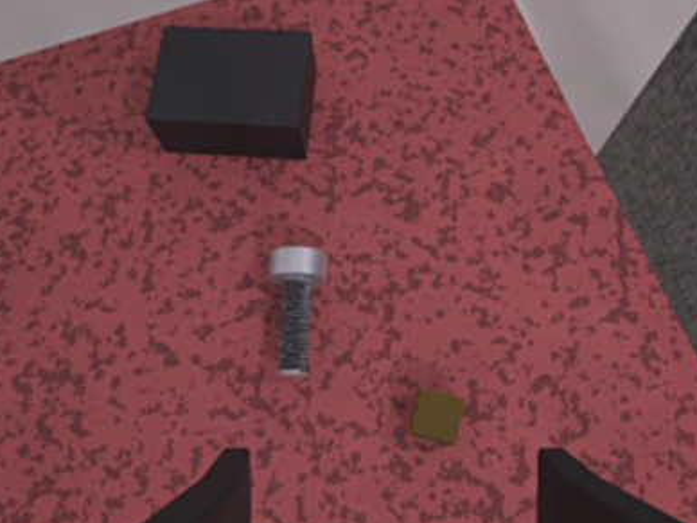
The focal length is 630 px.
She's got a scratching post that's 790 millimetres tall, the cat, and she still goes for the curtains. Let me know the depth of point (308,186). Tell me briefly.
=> The camera is 449 millimetres from point (308,186).
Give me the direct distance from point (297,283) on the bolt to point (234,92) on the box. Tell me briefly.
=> Roughly 135 millimetres.
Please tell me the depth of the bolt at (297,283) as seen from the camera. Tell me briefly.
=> Its depth is about 399 millimetres.
